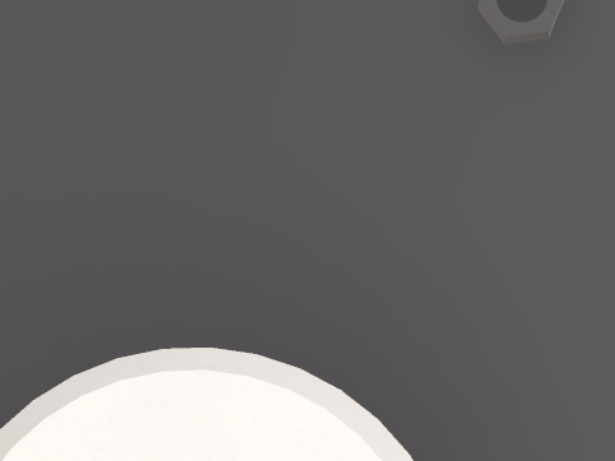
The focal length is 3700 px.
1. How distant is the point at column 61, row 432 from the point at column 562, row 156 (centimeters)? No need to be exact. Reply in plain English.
approx 10cm
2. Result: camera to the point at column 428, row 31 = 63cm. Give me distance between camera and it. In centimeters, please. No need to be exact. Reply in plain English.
The camera is 63cm from the point at column 428, row 31.
